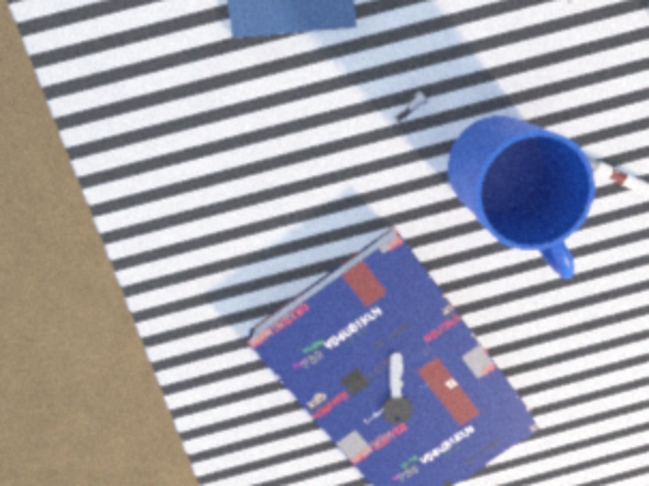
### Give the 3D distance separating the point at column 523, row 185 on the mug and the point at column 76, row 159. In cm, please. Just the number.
29.1

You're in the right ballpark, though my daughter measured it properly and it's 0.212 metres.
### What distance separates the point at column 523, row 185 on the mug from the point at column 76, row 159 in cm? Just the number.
21.2

